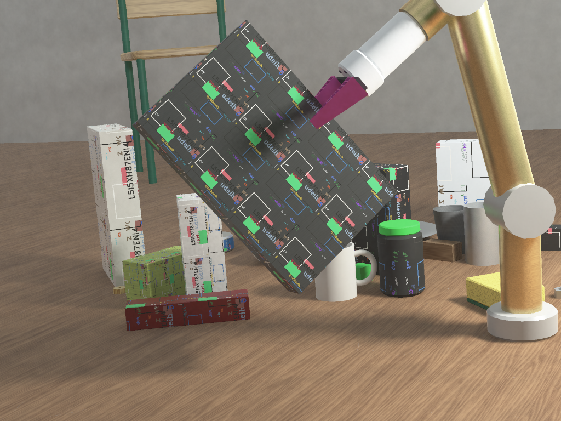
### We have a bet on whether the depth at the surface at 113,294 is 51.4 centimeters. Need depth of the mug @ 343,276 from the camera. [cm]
149.2

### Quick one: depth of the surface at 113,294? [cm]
166.1

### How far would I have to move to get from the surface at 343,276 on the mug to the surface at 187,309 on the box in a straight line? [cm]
26.6

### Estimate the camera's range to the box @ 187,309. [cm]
142.4

